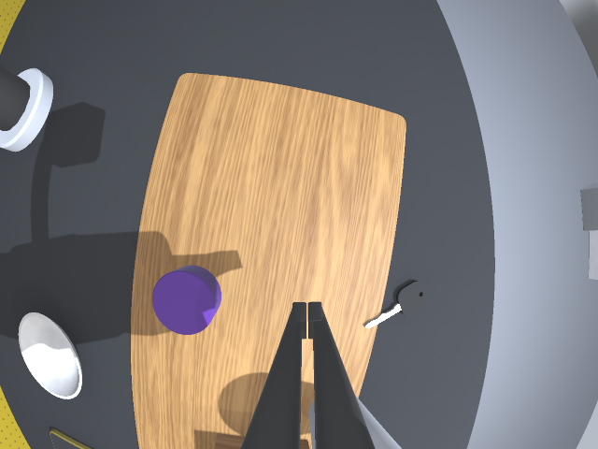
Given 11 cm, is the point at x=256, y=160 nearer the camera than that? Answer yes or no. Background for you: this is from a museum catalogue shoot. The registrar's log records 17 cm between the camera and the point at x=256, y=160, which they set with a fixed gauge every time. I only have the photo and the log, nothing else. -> no
